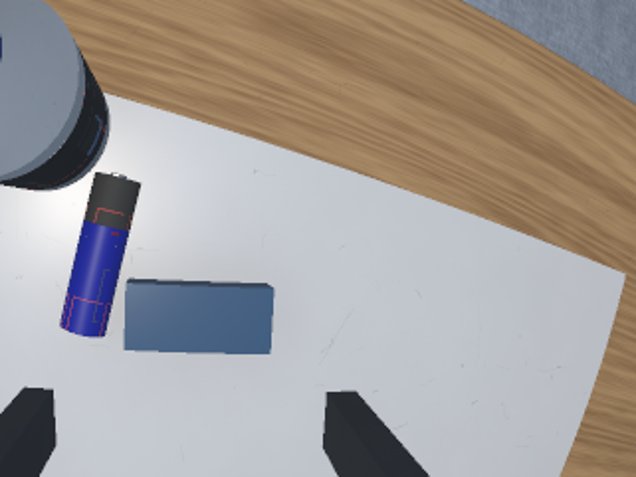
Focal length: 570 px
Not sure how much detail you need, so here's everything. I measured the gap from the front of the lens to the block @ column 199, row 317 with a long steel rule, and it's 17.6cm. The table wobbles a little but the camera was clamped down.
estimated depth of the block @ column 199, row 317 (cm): 17.6
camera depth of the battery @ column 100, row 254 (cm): 16.6
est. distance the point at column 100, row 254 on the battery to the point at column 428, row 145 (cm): 12.4
